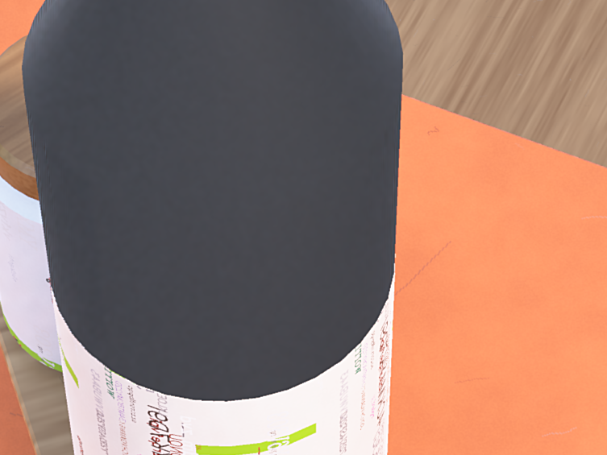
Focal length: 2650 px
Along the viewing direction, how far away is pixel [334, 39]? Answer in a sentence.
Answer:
The distance between the lens and pixel [334, 39] is 58.3 cm.
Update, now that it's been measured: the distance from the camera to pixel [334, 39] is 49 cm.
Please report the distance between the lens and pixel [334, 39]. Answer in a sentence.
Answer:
Seen from the camera, pixel [334, 39] lies at a depth of 49 cm.
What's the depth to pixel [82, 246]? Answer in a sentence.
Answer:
The z-distance from the camera to pixel [82, 246] is 51.8 cm.
